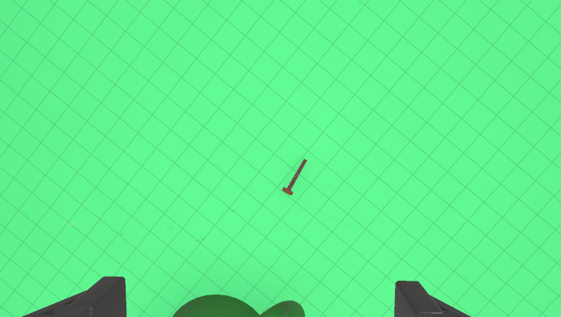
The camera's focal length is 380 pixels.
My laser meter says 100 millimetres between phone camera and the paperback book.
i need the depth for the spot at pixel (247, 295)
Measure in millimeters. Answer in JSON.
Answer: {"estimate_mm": 251}
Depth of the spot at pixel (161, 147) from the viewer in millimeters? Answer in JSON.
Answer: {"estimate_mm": 246}
